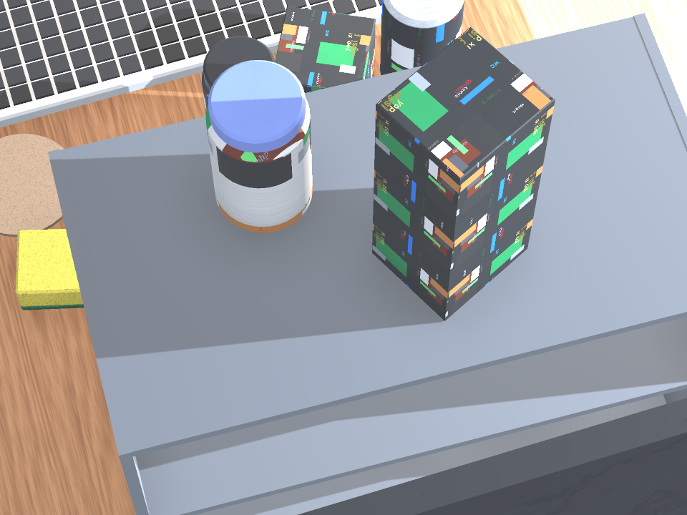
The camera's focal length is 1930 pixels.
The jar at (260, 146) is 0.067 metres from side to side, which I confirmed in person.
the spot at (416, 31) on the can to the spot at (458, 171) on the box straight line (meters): 0.515
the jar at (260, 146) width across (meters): 0.067
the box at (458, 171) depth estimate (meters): 1.152
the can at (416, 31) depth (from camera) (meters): 1.648
